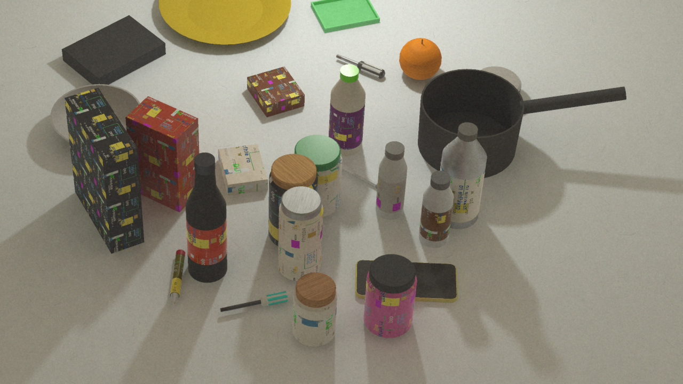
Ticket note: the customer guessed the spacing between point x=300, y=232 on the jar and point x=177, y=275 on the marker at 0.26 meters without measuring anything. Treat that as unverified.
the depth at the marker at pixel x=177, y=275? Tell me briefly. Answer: It's 2.33 meters away.
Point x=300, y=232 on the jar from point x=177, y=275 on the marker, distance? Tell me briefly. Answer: Close to 0.21 meters.
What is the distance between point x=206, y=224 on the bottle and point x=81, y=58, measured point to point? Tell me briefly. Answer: Just about 0.55 meters.
